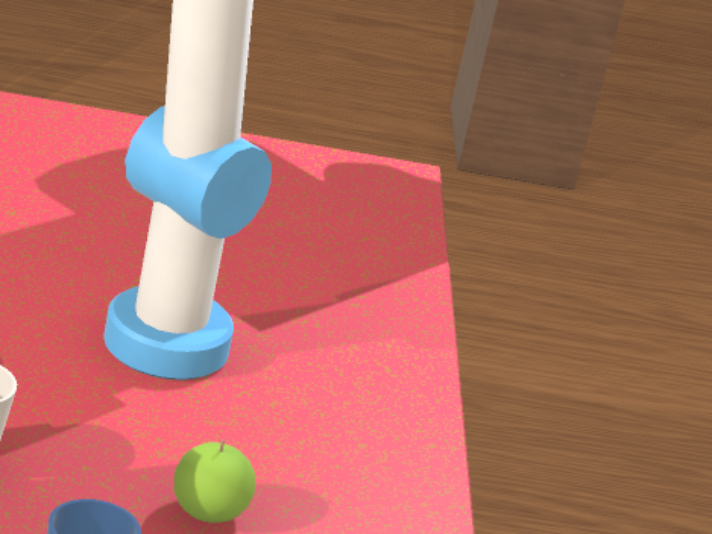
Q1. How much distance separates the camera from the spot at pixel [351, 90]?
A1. 4.54 meters from the camera.

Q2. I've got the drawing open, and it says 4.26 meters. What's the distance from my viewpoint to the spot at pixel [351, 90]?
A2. Depth: 4.26 meters.

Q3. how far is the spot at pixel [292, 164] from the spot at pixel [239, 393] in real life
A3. It comes to 0.44 meters.

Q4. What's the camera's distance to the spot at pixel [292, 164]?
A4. The depth is 2.33 meters.

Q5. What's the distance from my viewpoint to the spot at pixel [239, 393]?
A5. Depth: 1.94 meters.

